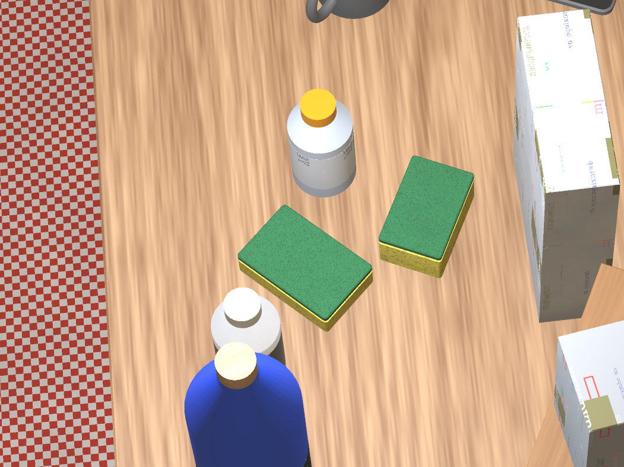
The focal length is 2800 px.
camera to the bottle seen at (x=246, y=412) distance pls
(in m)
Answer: Roughly 2.02 metres.
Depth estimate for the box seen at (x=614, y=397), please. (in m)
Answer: Roughly 1.96 metres.
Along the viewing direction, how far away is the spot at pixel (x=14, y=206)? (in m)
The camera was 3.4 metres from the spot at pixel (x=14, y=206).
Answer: 3.4 metres.
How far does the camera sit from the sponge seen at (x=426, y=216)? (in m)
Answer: Roughly 2.32 metres.
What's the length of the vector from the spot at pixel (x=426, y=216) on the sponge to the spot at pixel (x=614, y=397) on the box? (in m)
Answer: Roughly 0.42 metres.
